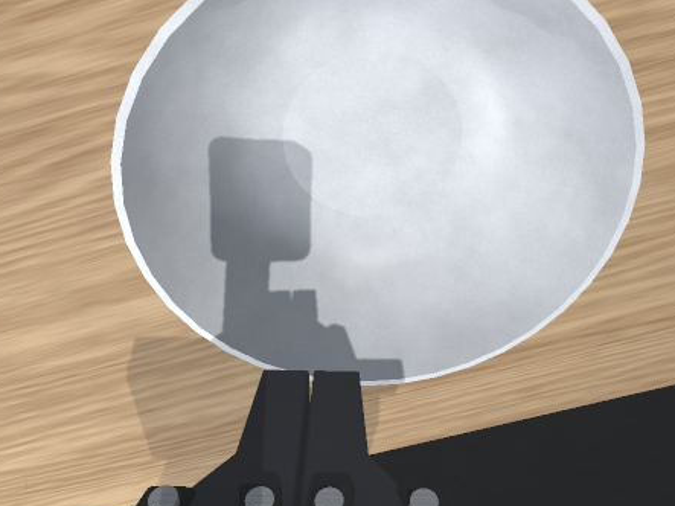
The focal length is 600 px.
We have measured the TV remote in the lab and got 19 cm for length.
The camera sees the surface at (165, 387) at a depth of 35.2 cm.
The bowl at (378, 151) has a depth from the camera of 26.1 cm.
